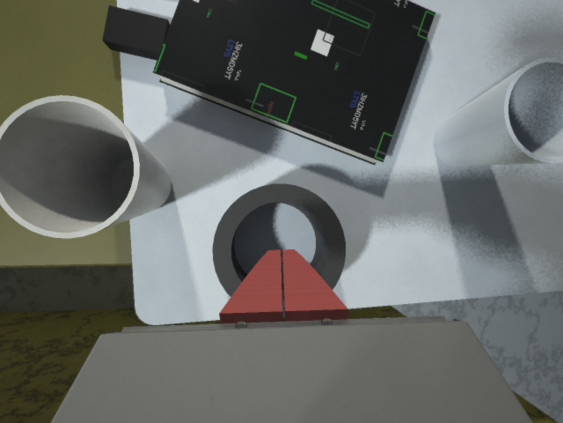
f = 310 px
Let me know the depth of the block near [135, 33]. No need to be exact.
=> approx. 10 inches
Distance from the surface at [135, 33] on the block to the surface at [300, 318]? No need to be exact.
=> approx. 10 inches
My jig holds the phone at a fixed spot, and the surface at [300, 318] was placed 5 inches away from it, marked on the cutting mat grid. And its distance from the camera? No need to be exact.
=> 5 inches
